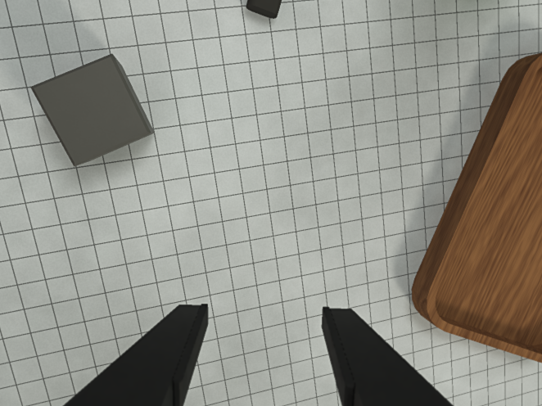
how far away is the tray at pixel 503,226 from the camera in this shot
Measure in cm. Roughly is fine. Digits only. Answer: 28
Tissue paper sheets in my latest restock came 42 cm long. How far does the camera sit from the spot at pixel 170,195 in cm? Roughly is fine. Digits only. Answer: 23
